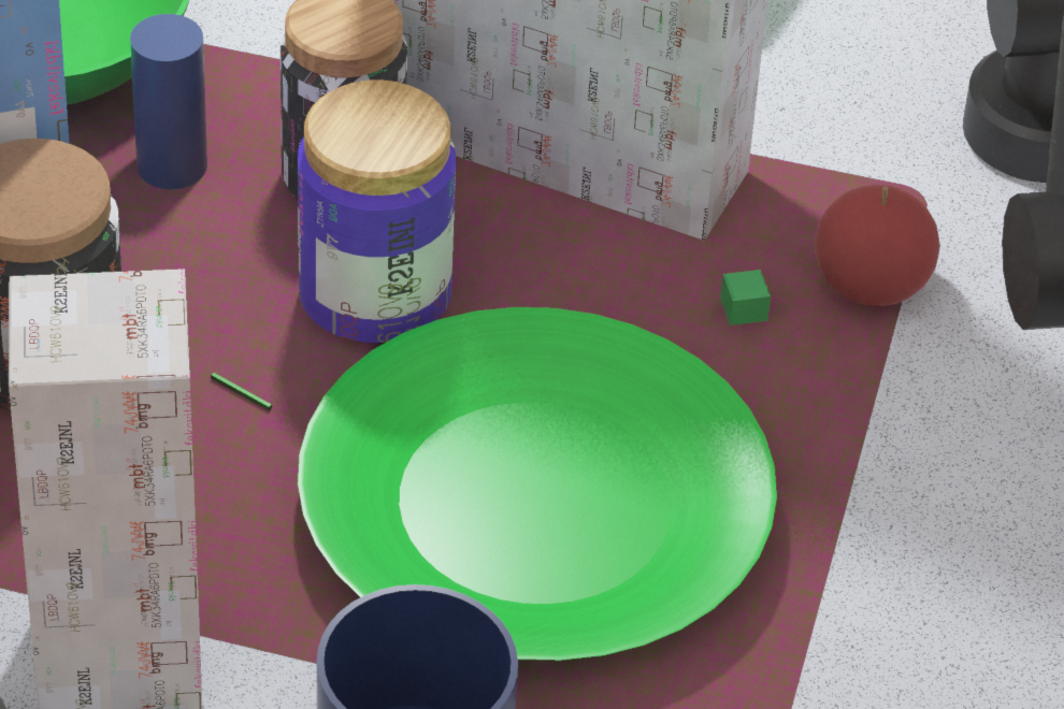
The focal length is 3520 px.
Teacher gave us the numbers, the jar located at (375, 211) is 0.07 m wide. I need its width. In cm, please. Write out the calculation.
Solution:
Actual size = 7.0 cm (your figure)
No estimate is needed, so the answer is 7.0 cm.
